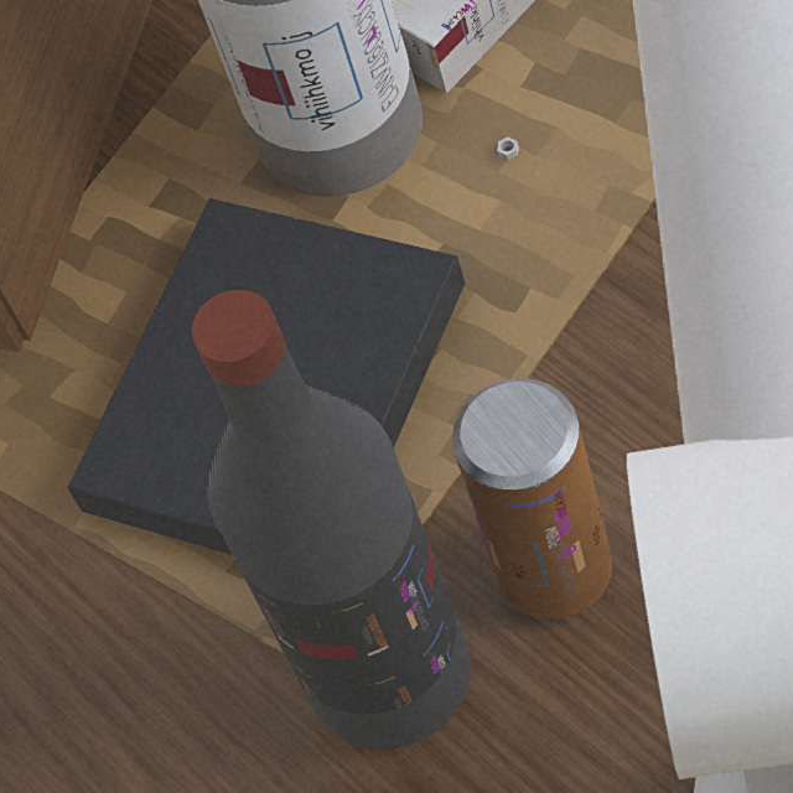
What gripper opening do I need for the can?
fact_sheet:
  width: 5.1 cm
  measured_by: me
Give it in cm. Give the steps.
True span = 5.1 cm (as stated)
No estimate is needed, so the answer is 5.1 cm.
